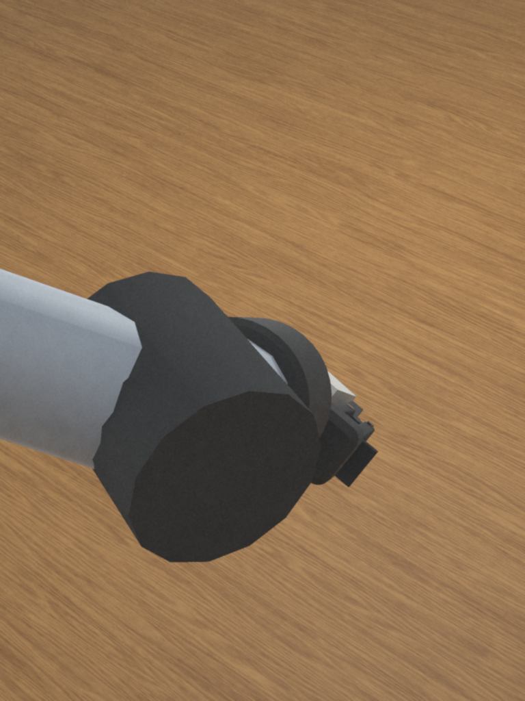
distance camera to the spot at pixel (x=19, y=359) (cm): 42.9
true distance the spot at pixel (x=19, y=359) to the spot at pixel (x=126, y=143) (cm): 272.7
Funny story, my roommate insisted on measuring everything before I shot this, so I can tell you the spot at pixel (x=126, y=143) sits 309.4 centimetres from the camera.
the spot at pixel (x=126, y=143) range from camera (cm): 309.4
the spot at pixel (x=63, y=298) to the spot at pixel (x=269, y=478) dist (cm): 9.9
